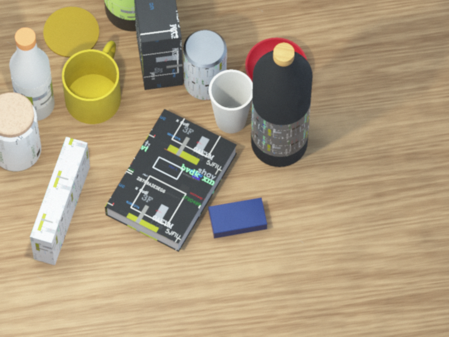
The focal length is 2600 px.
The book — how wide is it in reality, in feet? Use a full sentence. Edge to edge, the book spans 0.4 feet.
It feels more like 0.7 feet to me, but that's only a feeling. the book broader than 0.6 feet No.
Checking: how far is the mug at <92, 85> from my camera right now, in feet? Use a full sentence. The mug at <92, 85> sits 13.3 feet from the camera.
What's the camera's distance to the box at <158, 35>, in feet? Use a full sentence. The z-distance from the camera to the box at <158, 35> is 12.8 feet.
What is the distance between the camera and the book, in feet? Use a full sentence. The z-distance from the camera to the book is 13 feet.
